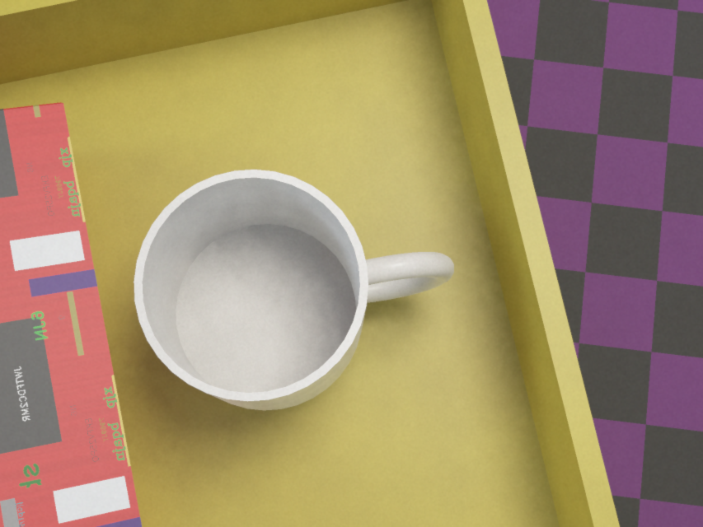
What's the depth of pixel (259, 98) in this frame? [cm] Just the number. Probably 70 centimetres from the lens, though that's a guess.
52
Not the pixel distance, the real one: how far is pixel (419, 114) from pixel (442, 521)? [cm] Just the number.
18
